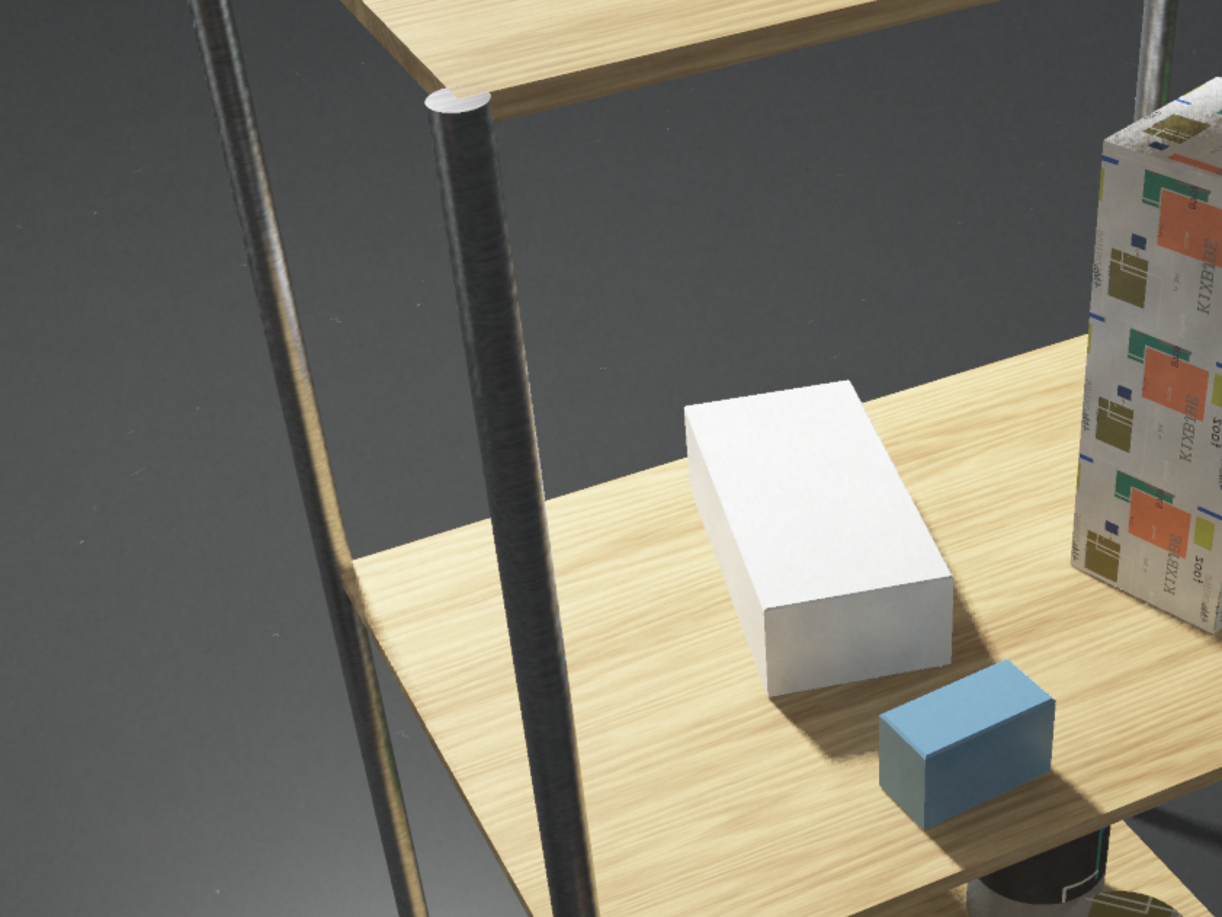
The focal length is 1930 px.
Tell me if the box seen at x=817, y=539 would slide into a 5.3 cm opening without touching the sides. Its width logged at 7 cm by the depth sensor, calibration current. No.
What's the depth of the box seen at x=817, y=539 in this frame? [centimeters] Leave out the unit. 64
